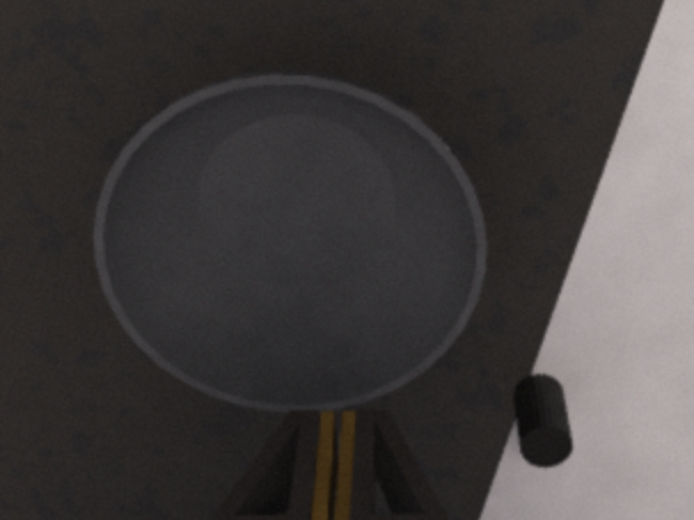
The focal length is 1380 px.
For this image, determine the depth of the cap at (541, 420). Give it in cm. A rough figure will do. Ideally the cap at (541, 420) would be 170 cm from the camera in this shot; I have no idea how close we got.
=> 48
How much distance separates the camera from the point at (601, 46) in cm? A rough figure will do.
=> 43
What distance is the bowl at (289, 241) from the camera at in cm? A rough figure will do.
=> 47
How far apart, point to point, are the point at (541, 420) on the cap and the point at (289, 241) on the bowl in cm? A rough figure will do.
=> 11
